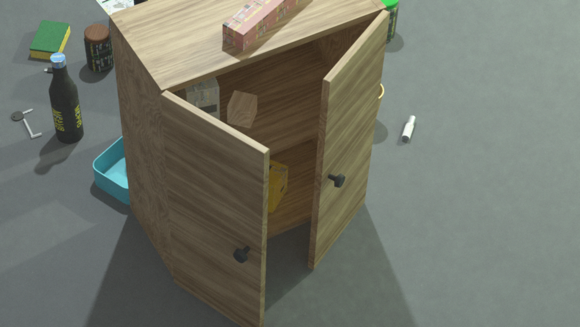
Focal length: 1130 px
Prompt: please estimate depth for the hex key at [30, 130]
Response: 8.2 feet.

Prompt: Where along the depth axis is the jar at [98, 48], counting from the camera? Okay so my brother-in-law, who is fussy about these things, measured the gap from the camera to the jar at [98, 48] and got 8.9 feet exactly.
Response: 8.9 feet.

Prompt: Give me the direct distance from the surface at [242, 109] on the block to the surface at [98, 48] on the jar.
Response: 2 feet.

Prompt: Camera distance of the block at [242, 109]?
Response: 7.4 feet.

